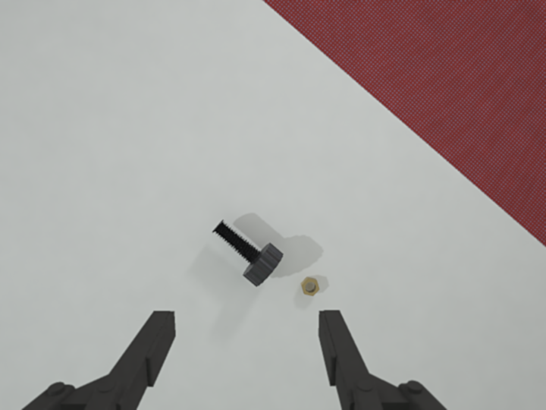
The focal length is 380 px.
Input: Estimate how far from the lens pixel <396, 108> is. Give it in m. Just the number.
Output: 1.279
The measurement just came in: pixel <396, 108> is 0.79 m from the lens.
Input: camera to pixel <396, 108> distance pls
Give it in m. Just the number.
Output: 0.79
